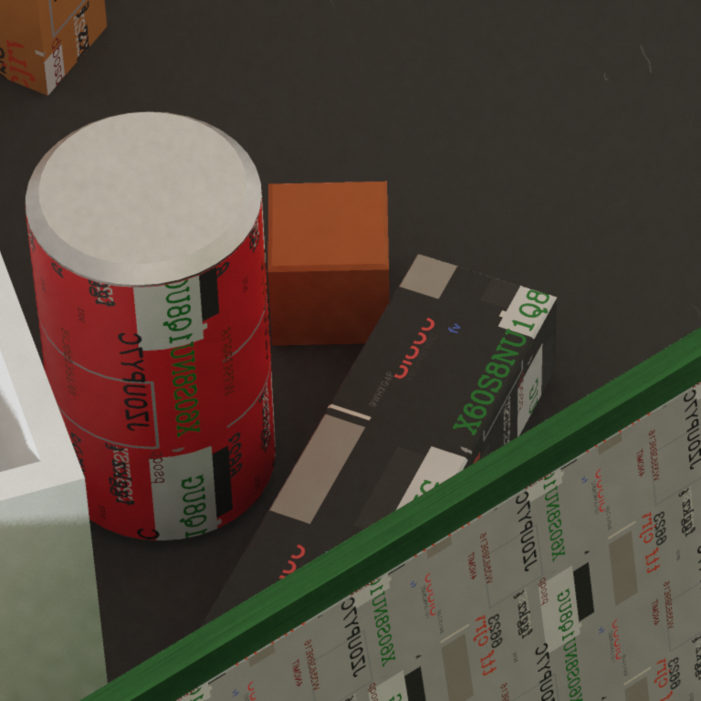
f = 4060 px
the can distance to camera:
112 centimetres
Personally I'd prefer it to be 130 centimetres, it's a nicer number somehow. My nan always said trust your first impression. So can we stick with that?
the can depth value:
112 centimetres
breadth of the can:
6 centimetres
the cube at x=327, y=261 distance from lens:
122 centimetres
